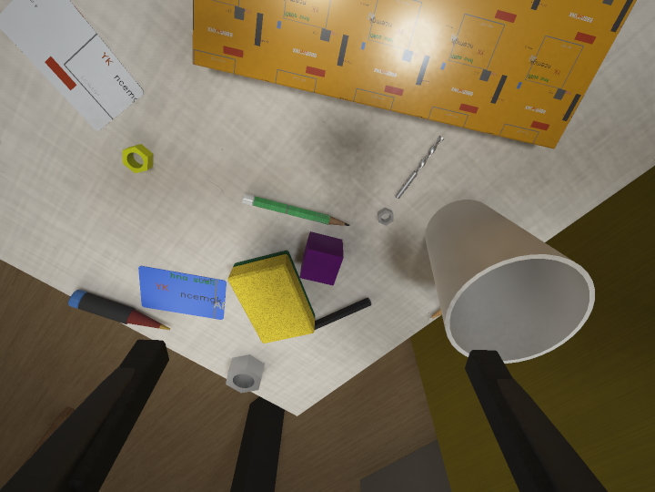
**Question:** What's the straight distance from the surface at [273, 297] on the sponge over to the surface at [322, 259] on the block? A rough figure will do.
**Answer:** 7 centimetres

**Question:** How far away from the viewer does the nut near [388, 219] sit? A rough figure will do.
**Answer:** 30 centimetres

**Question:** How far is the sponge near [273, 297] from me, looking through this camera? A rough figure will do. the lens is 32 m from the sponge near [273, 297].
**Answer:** I think there's been a mix-up: it looks like 32 centimetres, not 32 m.

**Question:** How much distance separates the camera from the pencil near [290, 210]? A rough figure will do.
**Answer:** 29 centimetres

